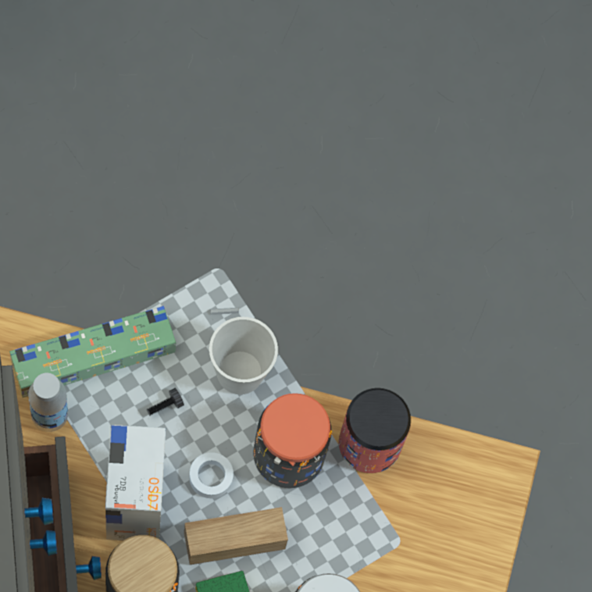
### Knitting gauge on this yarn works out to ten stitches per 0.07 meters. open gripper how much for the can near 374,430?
around 0.07 meters

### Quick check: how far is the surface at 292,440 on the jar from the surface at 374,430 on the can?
around 0.1 meters

